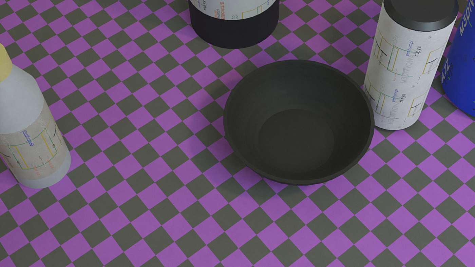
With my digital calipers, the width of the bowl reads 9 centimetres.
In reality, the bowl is 9 centimetres wide.
